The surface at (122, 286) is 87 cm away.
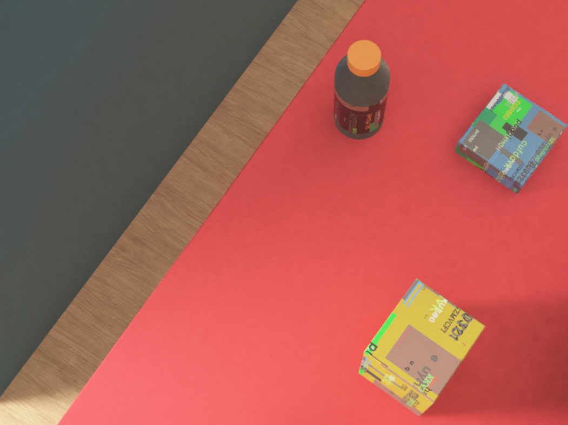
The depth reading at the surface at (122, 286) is 87 cm.
